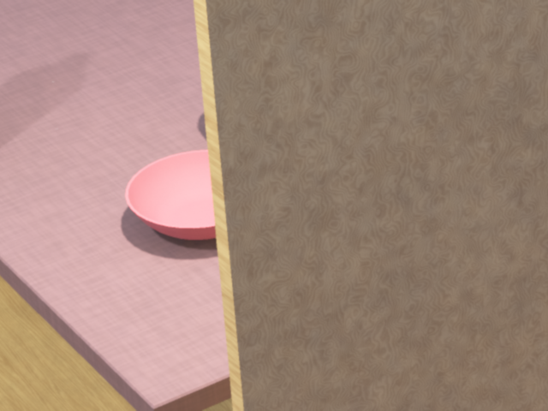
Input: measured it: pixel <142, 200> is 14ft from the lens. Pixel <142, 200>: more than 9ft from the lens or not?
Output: yes
